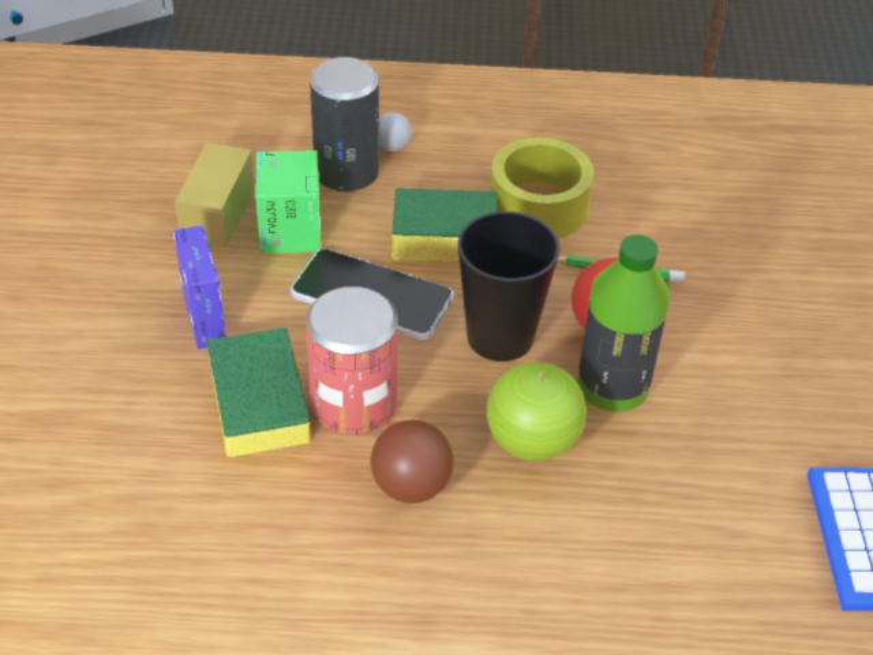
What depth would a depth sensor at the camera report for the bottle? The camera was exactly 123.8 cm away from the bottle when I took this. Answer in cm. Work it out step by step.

Distance = 123.8 cm (as stated)
Answer: 123.8 cm
